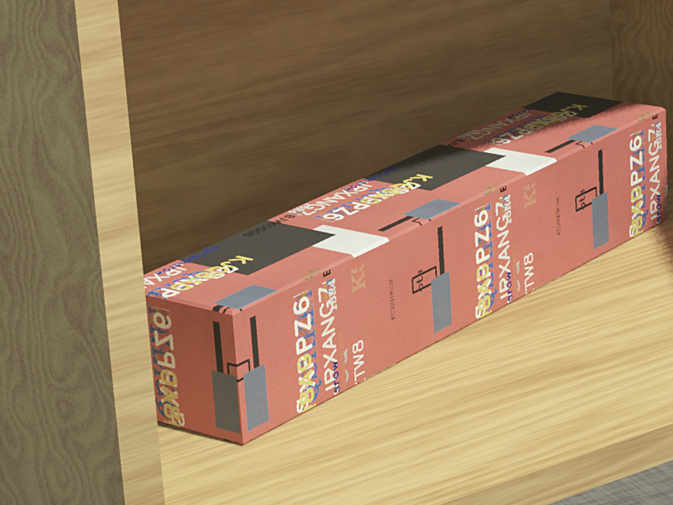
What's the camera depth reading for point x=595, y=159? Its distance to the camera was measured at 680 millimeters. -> 680 millimeters.
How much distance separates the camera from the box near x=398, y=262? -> 622 millimeters.
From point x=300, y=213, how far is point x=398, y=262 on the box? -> 31 millimeters.
